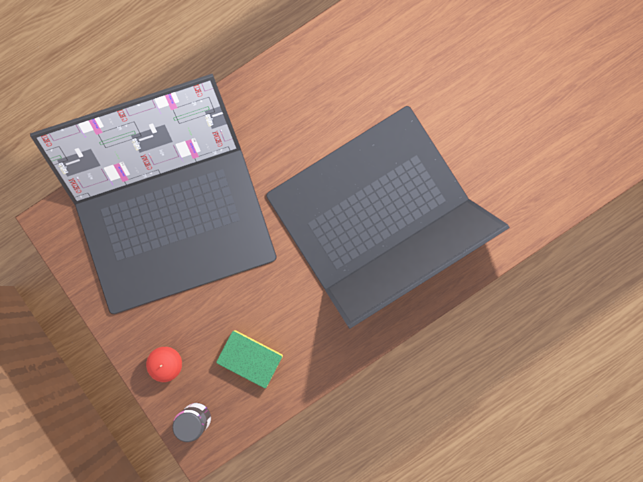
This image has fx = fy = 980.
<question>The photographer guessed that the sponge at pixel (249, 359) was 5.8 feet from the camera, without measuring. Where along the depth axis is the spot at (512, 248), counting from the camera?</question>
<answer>6.6 feet.</answer>
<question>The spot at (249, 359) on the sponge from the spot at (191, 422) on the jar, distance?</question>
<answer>0.6 feet.</answer>
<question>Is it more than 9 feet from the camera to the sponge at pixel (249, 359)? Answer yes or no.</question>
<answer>No.</answer>
